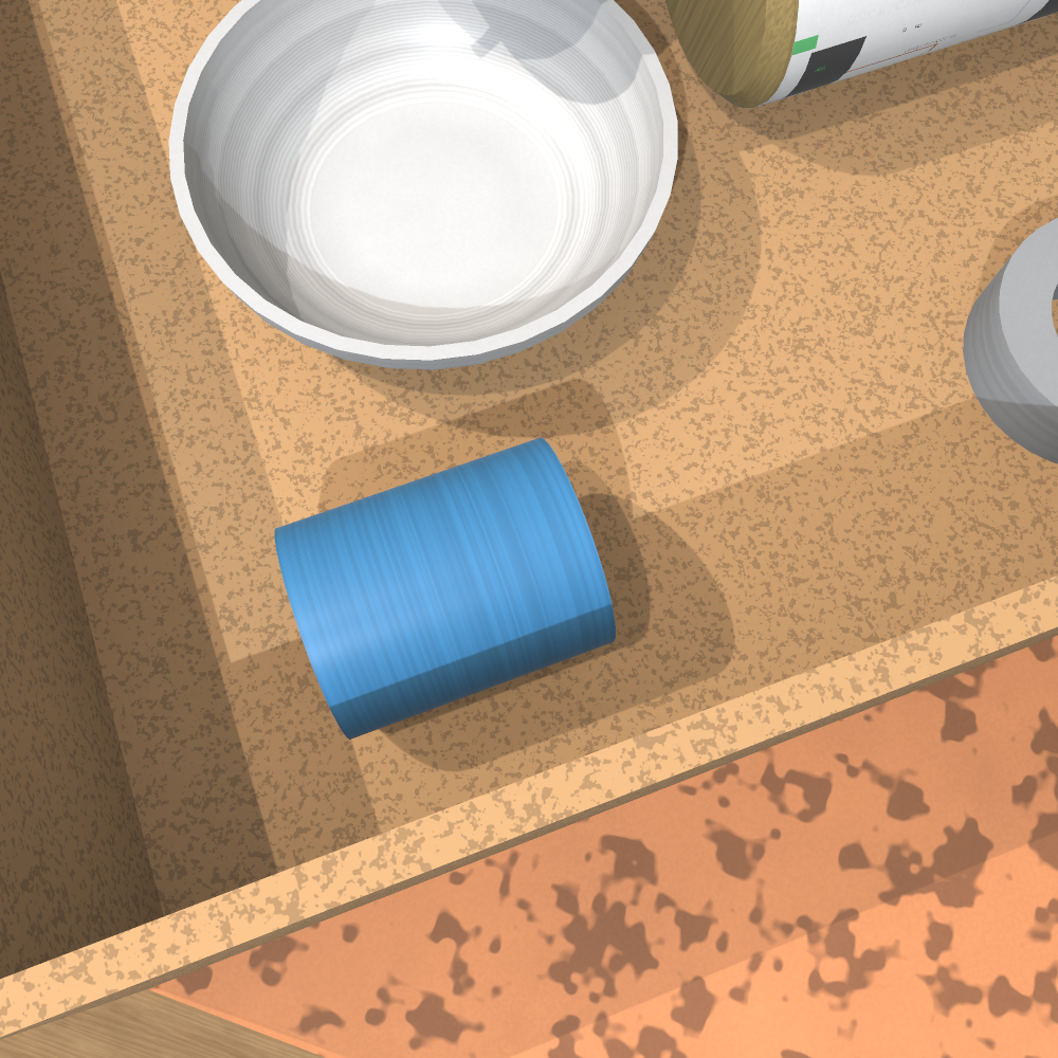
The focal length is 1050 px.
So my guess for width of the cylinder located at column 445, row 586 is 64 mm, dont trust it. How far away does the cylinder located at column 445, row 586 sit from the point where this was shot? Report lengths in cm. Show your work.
Actual size ≈ 5.2 cm
Endpoints: (301, 638), (589, 533)
Size in the image = √((589 − 301)² + (638 − 533)²) = 307 px
Depth = focal length × actual size / size in the image = 1050 × 5.2 / 307 = 17.8 cm
